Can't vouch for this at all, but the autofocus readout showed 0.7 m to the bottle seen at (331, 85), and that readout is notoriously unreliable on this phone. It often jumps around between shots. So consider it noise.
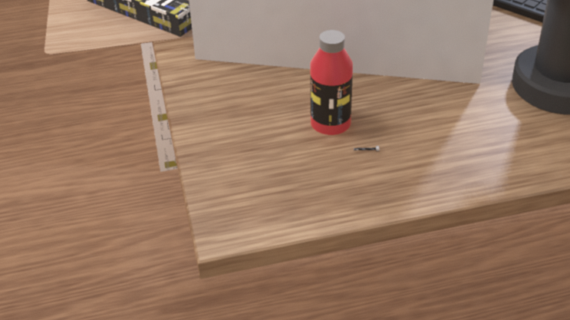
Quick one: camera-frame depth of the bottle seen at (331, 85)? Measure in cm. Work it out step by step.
Physical span ≈ 4.9 cm
Edge pixels: (311, 82), (351, 82)
Span in the image = 351 - 311 = 40 px
Focal length ≈ 780 px
Depth = focal length * physical span / span in the image = 780 * 4.9 / 40 = 95.6 cm
